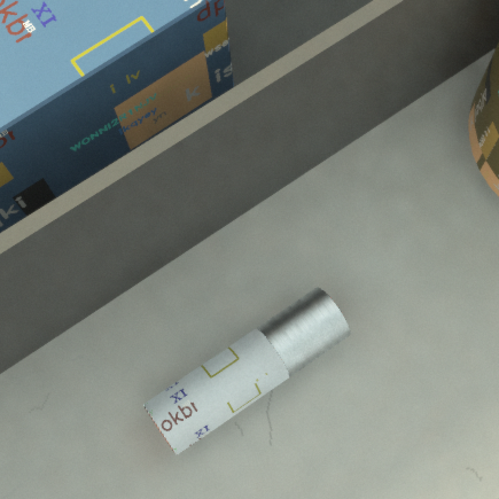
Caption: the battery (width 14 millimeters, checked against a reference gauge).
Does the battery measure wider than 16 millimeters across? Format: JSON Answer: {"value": false}
